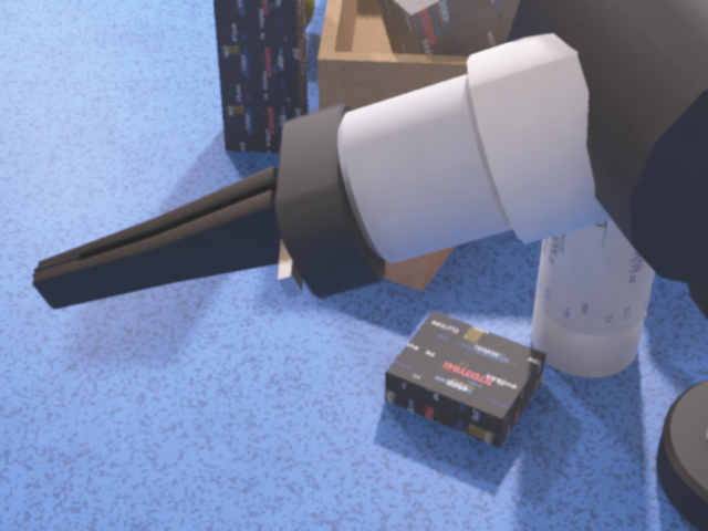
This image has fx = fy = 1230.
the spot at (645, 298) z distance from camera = 32.2 inches
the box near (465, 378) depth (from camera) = 31.8 inches
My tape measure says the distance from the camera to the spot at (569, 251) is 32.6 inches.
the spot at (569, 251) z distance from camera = 32.6 inches
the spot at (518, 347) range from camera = 34.3 inches
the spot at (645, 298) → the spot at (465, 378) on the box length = 5.5 inches
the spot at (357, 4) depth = 51.2 inches
